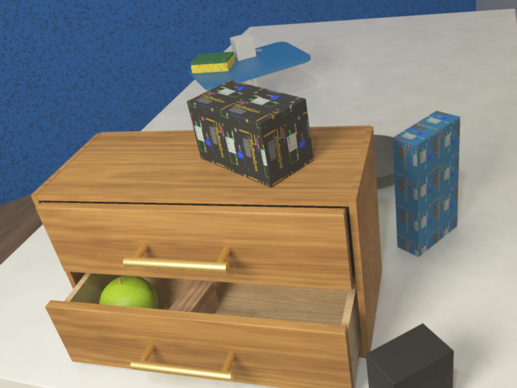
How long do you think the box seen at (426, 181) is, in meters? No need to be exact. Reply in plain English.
The overall length of the box seen at (426, 181) works out to 0.19 m.
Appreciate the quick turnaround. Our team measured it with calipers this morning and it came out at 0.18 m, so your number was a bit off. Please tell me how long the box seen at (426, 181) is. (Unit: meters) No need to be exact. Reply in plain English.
The true length of the box seen at (426, 181), not its pixel size, is 0.18 m.
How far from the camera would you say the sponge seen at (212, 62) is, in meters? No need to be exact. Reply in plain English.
The distance between the lens and the sponge seen at (212, 62) is 1.15 m.
